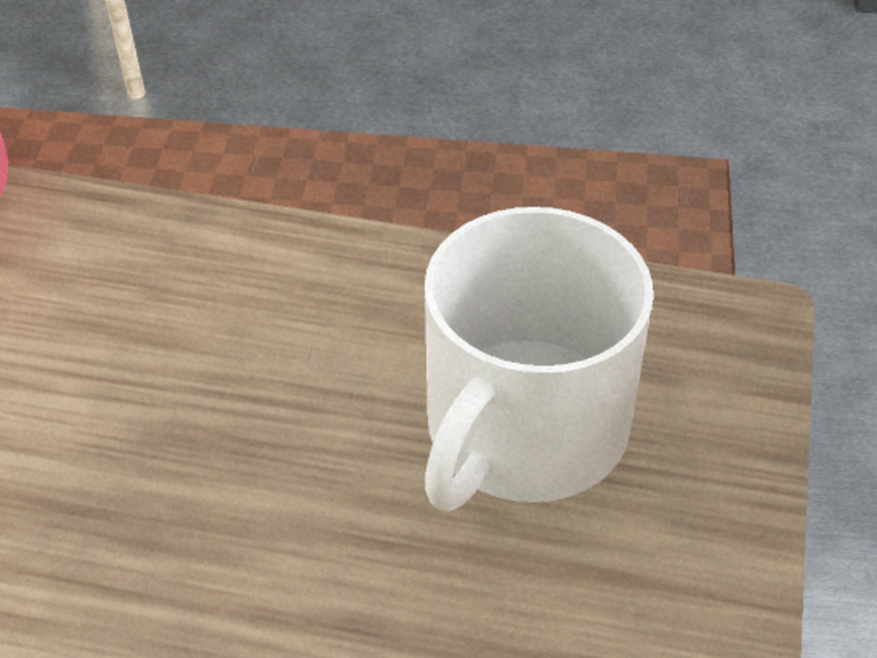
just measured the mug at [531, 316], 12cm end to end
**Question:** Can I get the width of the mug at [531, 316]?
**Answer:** Approximately 8.3cm

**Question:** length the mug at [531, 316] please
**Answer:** 12cm

